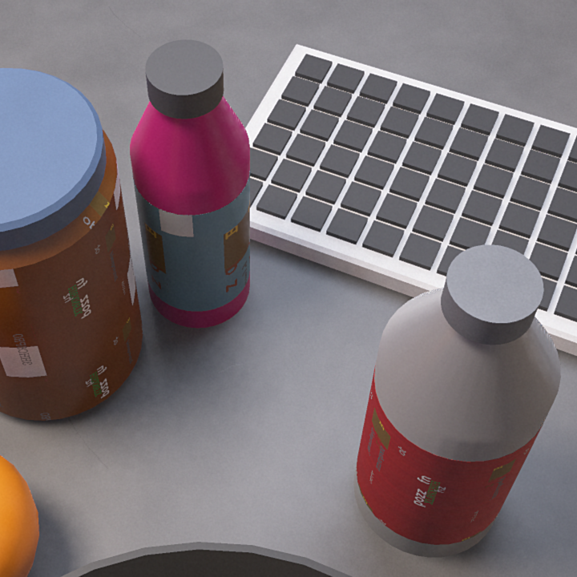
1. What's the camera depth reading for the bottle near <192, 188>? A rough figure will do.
43 cm
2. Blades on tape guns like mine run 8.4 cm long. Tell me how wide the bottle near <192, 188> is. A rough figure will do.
5 cm
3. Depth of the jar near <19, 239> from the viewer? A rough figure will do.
38 cm
